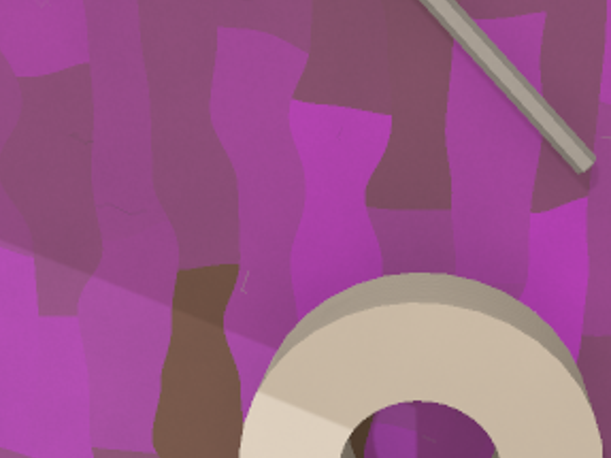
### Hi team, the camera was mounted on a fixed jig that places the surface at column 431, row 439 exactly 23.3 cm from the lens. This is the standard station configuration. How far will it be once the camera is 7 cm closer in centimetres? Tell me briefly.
That would be 16.3 cm.

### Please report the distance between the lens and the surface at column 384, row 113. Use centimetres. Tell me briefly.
Along the camera's viewing axis, the surface at column 384, row 113 is 21.5 cm out.

